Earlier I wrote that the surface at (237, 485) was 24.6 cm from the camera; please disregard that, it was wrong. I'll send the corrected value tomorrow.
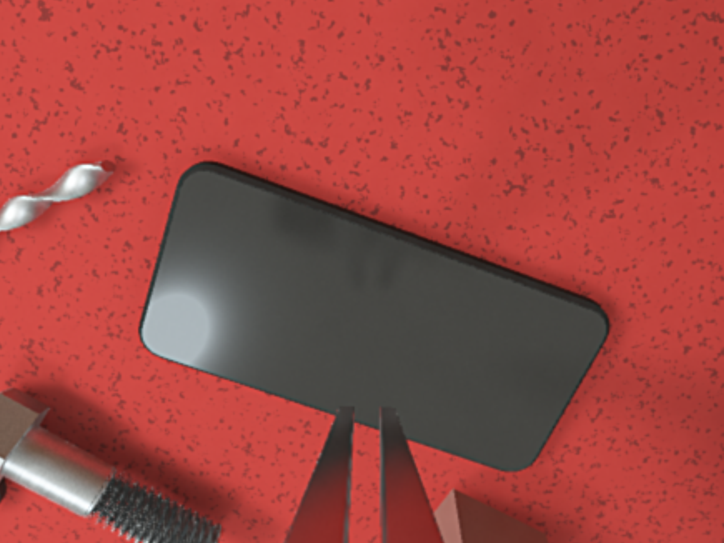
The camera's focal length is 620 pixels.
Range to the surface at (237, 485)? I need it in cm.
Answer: 24.8 cm
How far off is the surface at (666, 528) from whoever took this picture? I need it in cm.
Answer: 25 cm
